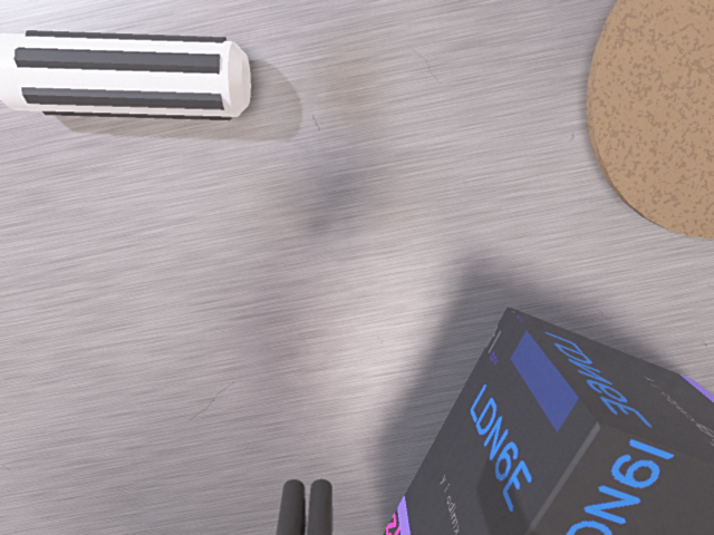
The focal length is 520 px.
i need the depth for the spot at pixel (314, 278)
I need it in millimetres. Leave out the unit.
170
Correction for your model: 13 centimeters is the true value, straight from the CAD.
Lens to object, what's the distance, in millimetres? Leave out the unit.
130
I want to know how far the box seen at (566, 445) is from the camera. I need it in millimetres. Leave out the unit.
91
